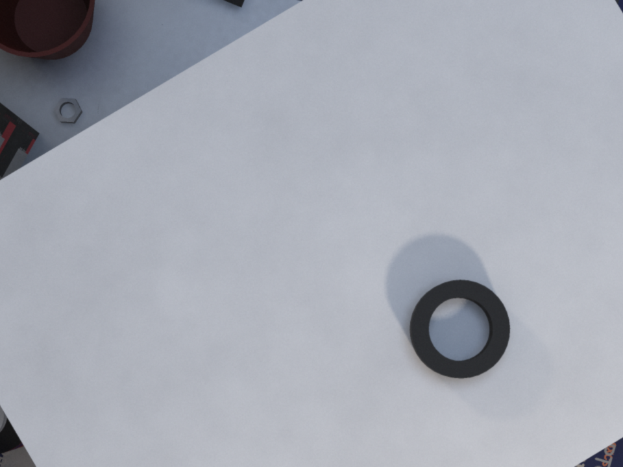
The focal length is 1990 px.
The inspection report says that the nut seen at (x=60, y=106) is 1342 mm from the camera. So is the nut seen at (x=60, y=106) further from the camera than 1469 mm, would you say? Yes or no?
no
